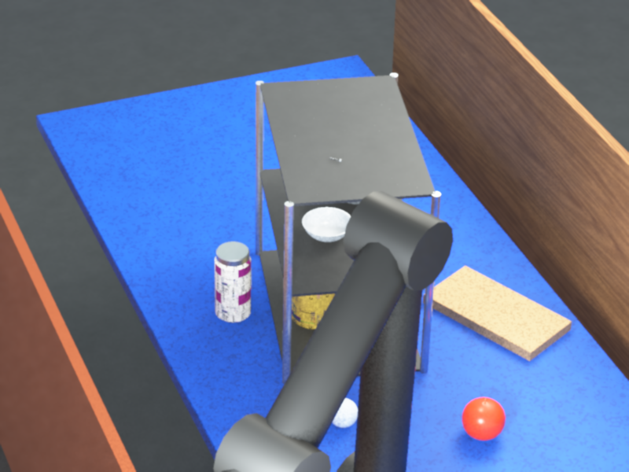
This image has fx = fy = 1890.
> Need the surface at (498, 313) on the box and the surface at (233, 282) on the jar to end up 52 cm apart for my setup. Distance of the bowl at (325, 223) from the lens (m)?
3.4m
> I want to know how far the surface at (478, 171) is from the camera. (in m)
4.03m
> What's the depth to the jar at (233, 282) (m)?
3.42m
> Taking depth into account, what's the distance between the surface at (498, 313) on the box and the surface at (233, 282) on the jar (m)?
0.5m
